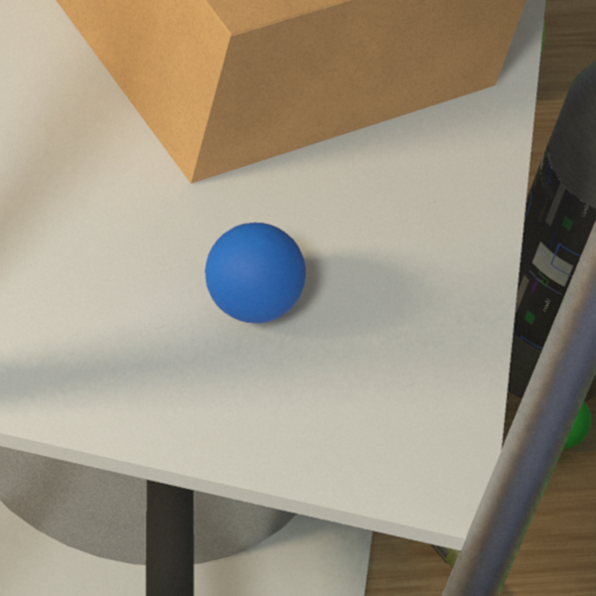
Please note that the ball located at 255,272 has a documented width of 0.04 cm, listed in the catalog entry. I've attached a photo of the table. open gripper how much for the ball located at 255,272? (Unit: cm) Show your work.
0.04 cm can't be right, so I'll go by the picture.
Depth: about 127.9 cm
Edge pixels: (205, 273), (305, 273)
Span in the image = 305 - 205 = 100 px
Focal length: about 3280 px
Real span = depth * span in the image / focal length = 127.9 * 100 / 3280 = 3.9 cm
